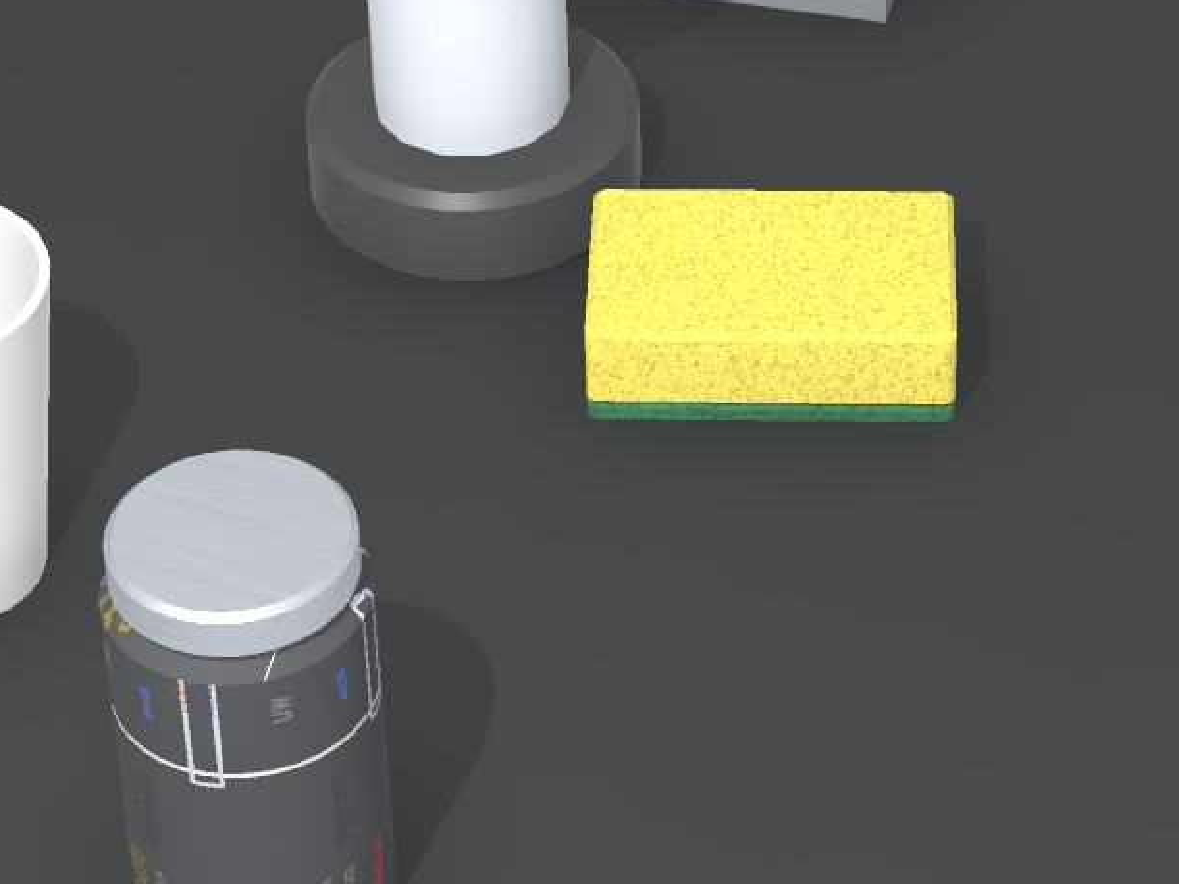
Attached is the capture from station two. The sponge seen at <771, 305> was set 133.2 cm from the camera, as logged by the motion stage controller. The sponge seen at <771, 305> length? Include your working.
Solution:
Depth = 133.2 cm (given)
Opposite edges: (586, 304), (954, 306)
Size in the image = √((954 − 586)² + (306 − 304)²) = 368 px
Focal length ≈ 4520 px
True size = depth × size in the image / focal length = 133.2 × 368 / 4520 = 10.8 cm
